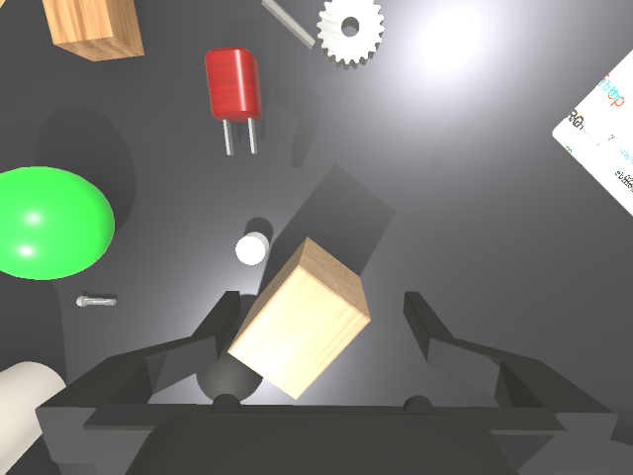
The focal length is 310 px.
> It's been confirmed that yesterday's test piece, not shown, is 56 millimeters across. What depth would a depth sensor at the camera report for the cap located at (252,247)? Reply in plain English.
Roughly 173 millimeters from the viewpoint.
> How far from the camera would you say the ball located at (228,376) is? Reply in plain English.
Close to 163 millimeters.
